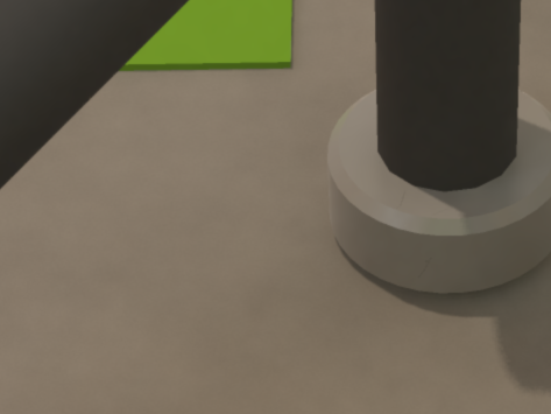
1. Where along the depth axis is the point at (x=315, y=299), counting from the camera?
926 mm
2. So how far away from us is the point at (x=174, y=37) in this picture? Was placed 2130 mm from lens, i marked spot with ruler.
2130 mm
